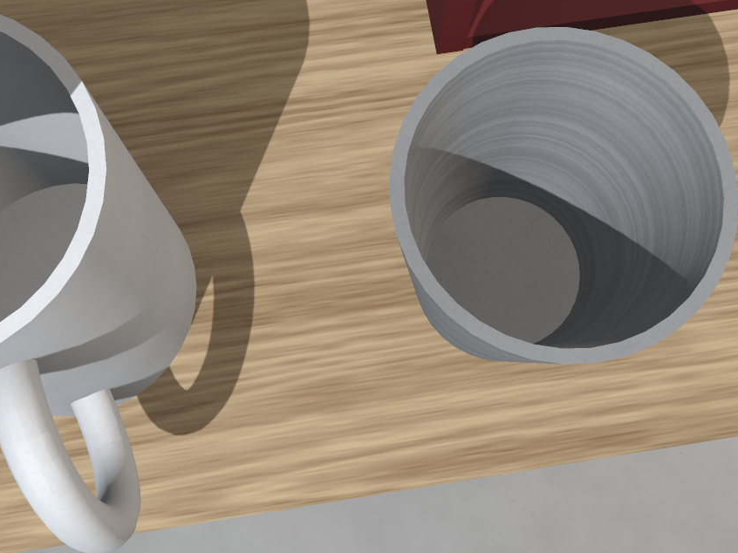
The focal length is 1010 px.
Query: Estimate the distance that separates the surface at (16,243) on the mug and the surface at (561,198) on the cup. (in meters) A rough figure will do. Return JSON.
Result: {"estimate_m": 0.15}
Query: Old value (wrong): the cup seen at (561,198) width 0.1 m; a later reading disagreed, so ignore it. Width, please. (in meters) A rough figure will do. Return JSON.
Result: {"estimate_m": 0.07}
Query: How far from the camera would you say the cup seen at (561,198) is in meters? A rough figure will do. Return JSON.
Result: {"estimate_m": 0.28}
